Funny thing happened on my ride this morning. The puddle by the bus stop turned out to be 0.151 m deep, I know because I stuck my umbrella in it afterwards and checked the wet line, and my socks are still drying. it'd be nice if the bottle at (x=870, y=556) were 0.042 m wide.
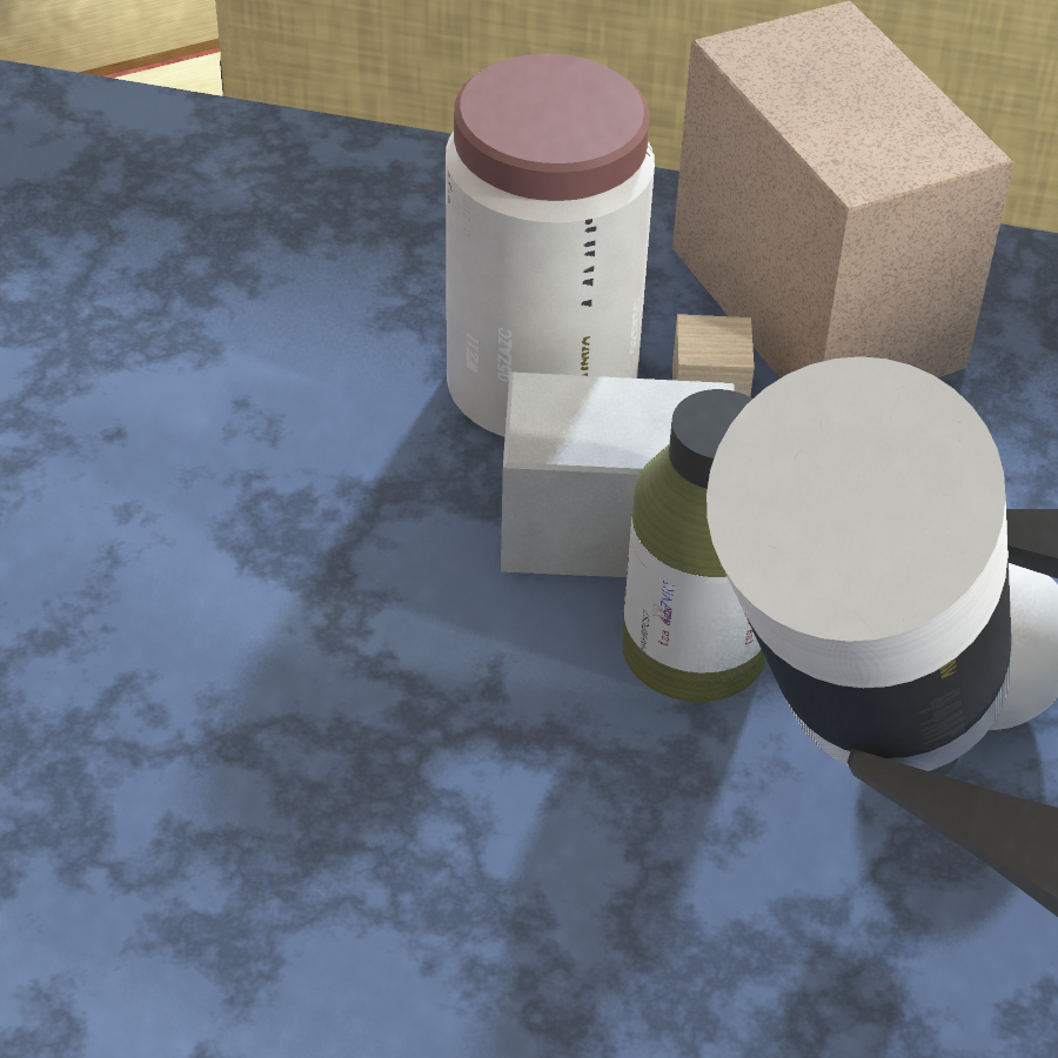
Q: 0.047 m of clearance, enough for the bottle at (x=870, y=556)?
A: No.
